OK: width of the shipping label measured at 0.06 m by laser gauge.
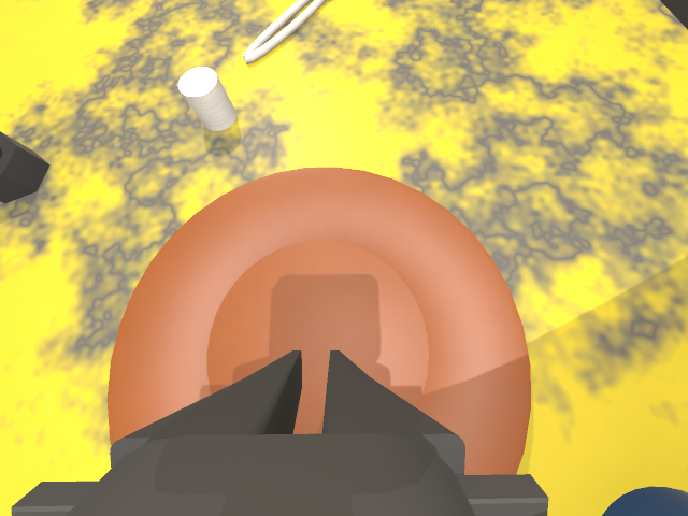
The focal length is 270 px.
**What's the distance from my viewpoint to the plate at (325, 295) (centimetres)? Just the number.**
15.7

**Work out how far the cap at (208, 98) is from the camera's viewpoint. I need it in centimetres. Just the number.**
17.7

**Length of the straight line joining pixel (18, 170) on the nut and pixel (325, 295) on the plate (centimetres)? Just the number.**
22.3

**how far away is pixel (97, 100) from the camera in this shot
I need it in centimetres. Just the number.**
21.8

